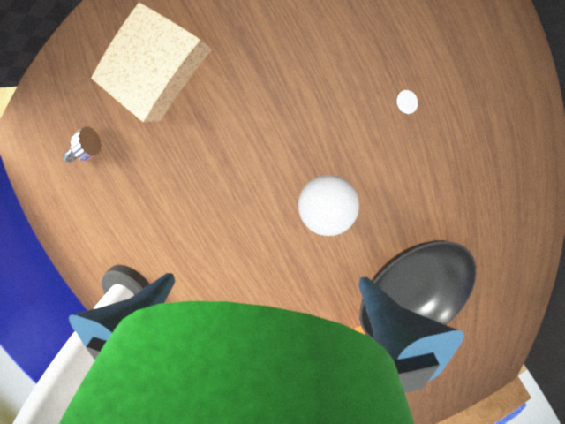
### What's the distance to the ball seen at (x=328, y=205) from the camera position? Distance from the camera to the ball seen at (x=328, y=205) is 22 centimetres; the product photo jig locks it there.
22 centimetres, as you mentioned.

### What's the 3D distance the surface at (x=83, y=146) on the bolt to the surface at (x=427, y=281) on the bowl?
Straight line: 49.7 centimetres.

